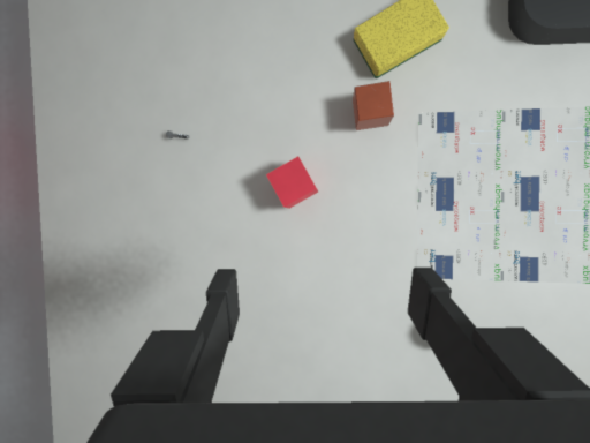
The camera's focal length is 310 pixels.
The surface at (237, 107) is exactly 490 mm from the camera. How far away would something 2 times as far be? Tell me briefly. That comes to 980 mm.
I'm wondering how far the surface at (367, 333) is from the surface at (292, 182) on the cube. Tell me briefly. It comes to 254 mm.
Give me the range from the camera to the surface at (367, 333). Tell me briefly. It's 466 mm away.
